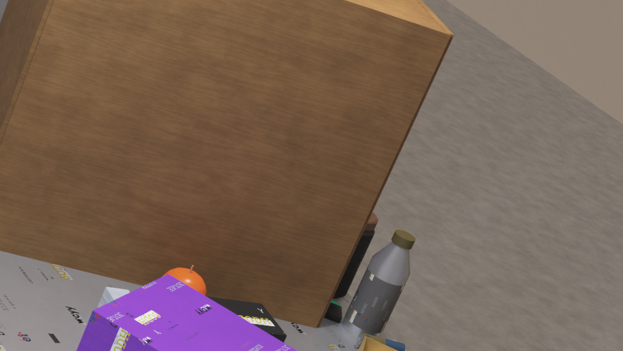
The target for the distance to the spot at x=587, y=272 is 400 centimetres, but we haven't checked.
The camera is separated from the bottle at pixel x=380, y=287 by 223 centimetres.
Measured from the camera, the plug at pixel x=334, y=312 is 228 centimetres away.
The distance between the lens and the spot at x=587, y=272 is 535 centimetres.
